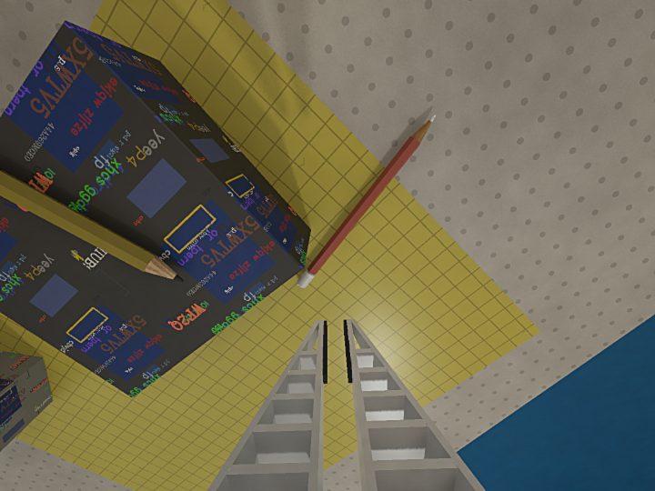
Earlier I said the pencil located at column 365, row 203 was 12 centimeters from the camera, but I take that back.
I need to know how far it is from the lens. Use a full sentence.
The z-distance from the camera to the pencil located at column 365, row 203 is 18 centimeters.
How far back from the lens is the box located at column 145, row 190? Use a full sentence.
Along the camera's viewing axis, the box located at column 145, row 190 is 12.3 centimeters out.
